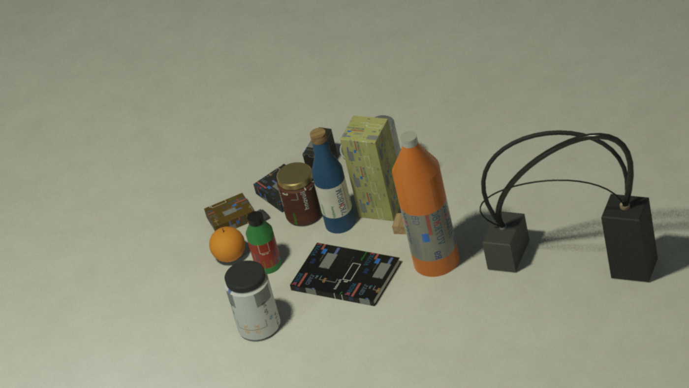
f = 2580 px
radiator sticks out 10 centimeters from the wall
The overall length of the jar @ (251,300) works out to 15 centimeters.
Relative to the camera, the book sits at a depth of 488 centimeters.
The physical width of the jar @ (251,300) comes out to 8 centimeters.
